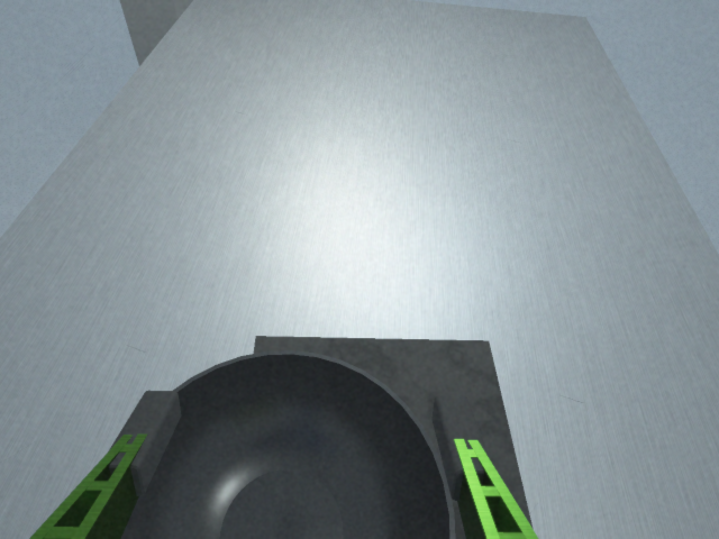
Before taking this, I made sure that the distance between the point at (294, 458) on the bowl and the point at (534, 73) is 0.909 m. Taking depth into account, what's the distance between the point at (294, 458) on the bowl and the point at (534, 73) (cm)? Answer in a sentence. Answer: No need to estimate: it's 90.9 centimetres.
